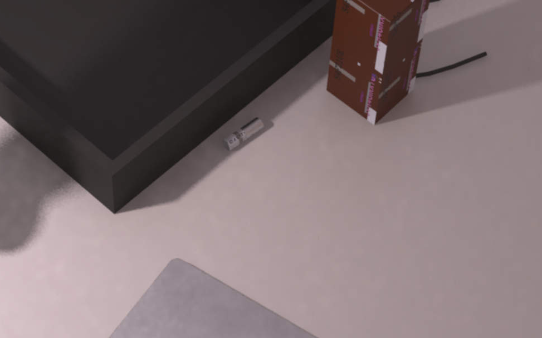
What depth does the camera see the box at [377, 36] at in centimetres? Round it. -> The box at [377, 36] sits about 184 cm away.
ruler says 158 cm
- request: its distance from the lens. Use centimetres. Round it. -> Based on your figure, 158 cm.
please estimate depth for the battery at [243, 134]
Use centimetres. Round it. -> The depth is 166 cm.
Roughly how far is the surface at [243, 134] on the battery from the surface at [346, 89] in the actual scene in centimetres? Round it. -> 11 cm
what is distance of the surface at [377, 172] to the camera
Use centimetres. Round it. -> The depth is 165 cm.
